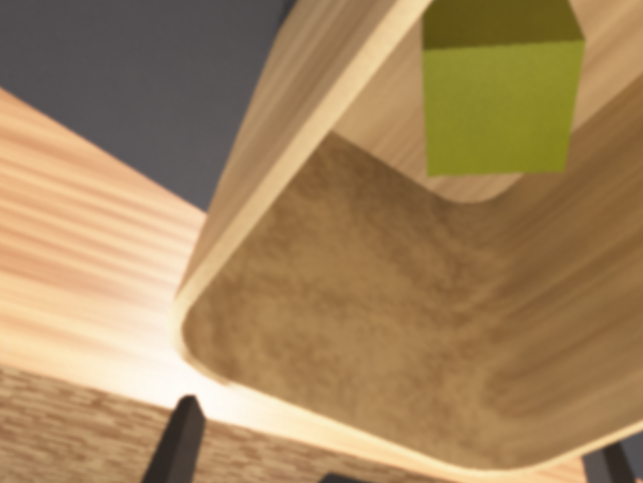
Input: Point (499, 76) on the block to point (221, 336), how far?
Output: About 7 centimeters.
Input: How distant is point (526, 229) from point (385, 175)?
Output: About 4.1 centimeters.
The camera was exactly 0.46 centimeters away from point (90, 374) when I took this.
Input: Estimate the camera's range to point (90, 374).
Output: 0.46 centimeters can't be right. It looks like about 27.7 centimeters.
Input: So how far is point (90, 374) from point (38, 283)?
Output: About 6.5 centimeters.
